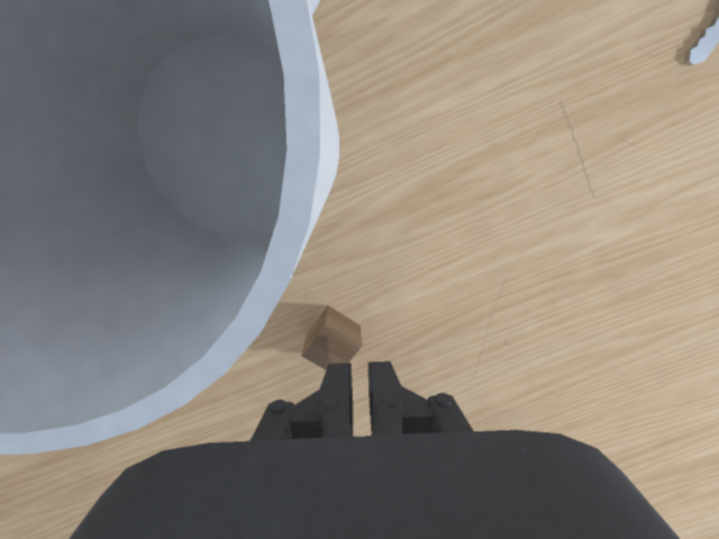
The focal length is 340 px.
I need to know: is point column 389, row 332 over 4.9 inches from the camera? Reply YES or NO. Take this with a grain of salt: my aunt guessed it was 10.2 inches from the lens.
YES
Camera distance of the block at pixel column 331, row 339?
5.3 inches
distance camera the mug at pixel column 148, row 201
4.7 inches
